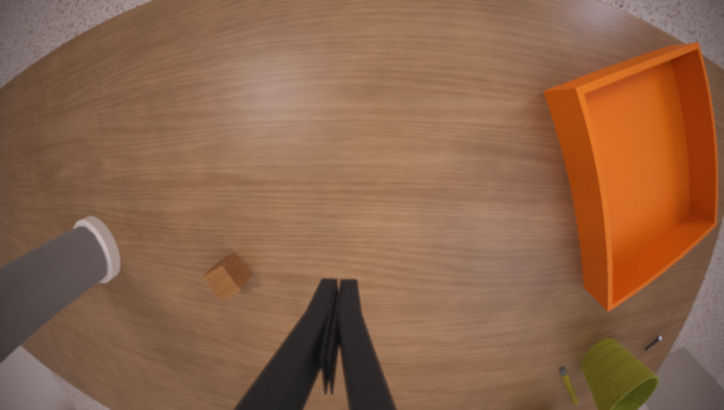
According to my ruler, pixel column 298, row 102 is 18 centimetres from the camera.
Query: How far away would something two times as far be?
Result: 36 centimetres.
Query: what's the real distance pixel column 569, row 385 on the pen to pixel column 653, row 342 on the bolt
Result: 13.9 centimetres.
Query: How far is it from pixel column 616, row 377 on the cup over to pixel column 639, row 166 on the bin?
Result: 18.8 centimetres.
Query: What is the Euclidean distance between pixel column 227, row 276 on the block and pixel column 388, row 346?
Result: 13.8 centimetres.
